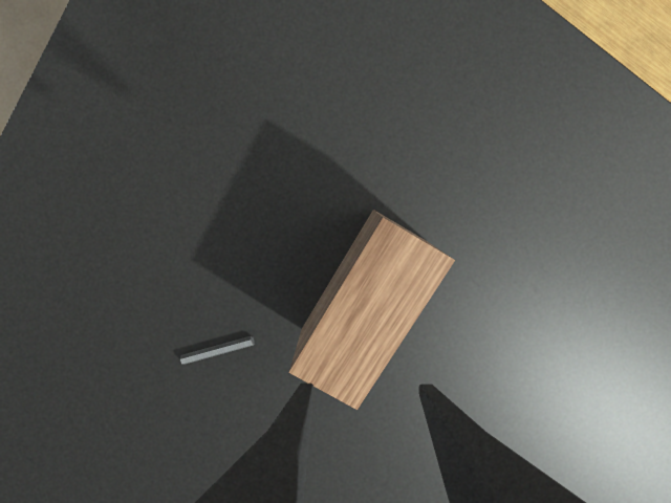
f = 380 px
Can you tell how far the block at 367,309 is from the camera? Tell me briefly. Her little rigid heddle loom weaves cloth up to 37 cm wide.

Estimated at 20.7 cm.

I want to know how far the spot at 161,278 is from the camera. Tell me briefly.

About 27.6 cm.

